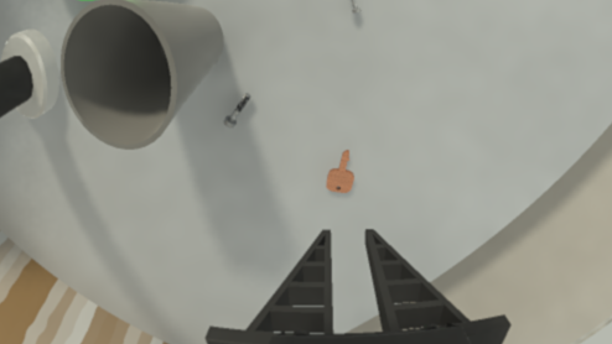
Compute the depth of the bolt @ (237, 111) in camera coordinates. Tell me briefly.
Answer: It's roughly 215 mm from the lens.
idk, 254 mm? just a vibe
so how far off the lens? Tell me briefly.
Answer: Its depth is about 215 mm.
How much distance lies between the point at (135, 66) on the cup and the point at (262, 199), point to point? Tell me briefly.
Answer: Approximately 154 mm.
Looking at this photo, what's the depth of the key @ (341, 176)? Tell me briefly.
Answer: It's about 242 mm away.
